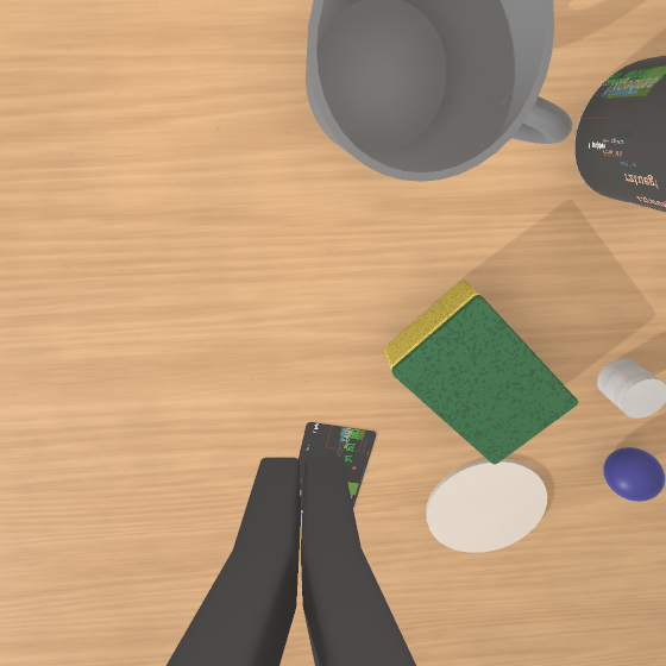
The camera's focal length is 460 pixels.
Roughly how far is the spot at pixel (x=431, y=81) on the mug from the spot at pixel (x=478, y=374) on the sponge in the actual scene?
roughly 6.7in
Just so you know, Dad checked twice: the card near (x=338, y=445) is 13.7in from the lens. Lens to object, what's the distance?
13.7in from the camera.
